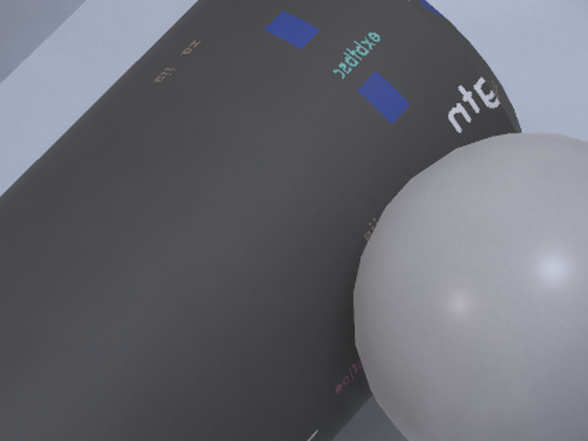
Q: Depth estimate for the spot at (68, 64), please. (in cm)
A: 54cm
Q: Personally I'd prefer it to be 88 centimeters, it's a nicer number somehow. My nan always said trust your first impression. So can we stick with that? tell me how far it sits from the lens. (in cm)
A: 54cm
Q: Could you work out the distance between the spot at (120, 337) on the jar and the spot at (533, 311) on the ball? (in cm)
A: 6.6cm
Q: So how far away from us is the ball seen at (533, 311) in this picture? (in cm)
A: 40.7cm
